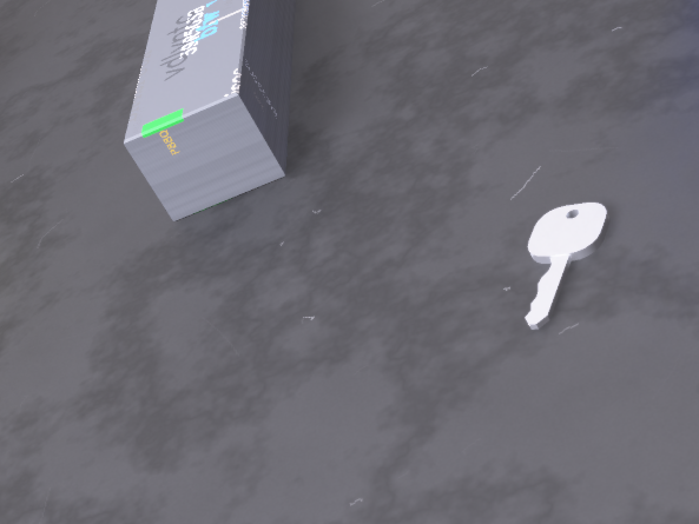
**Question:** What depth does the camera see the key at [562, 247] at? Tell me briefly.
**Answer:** Close to 421 millimeters.

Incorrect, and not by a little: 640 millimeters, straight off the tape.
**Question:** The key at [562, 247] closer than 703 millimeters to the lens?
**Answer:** Yes.

